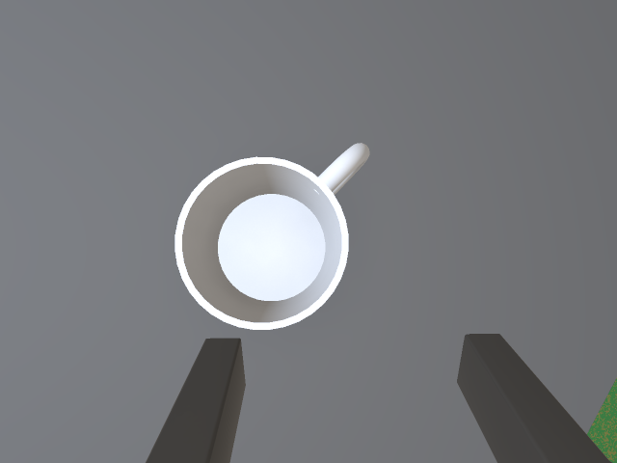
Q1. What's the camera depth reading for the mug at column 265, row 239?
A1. 23.6 centimetres, roughly.

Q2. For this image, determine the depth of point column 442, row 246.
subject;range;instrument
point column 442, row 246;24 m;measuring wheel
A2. Roughly 24.5 centimetres. The 24 m figure must have the wrong number or unit.

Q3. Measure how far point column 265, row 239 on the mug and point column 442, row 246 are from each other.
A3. About 11.7 centimetres, straight-line.

